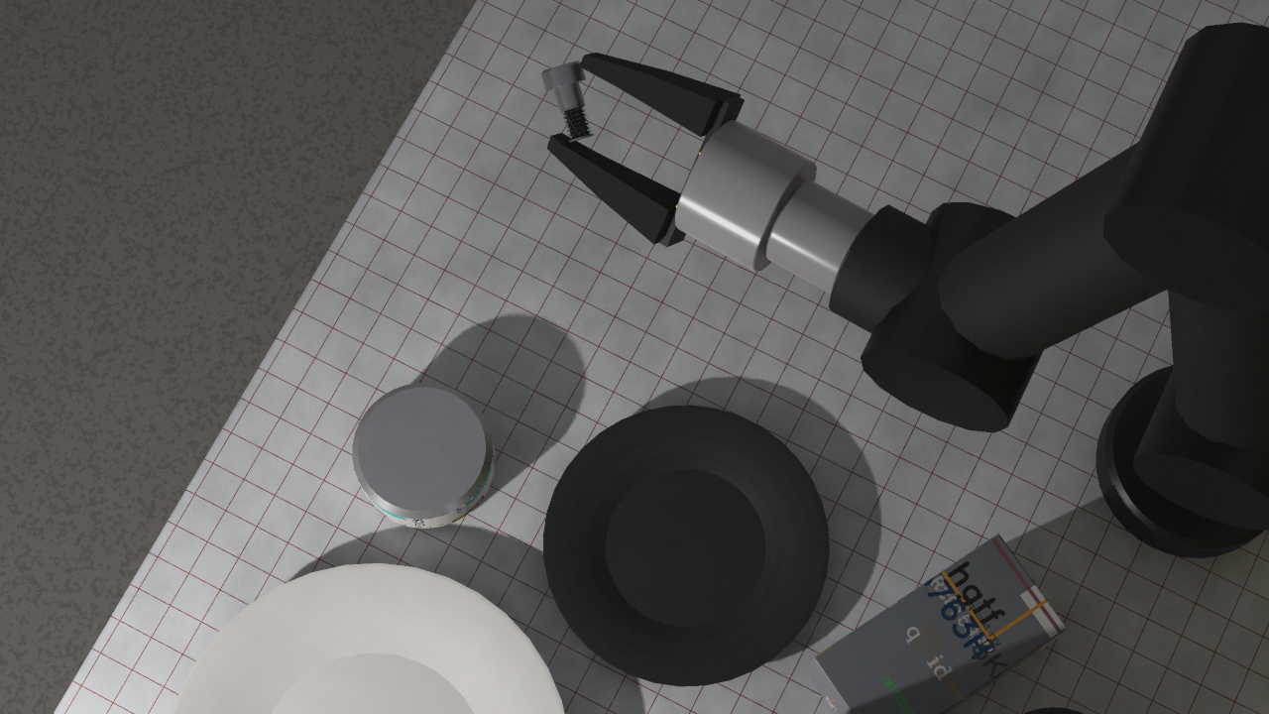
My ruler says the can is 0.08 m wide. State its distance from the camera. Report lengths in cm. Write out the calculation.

True size = 8.0 cm, as given
Edge pixels: (357, 479), (490, 431)
Size in pixels = √((490 − 357)² + (479 − 431)²) = 141 px
Focal length ≈ 2140 px
Depth = focal length × true size ÷ size in pixels = 2140 × 8.0 ÷ 141 = 121.4 cm
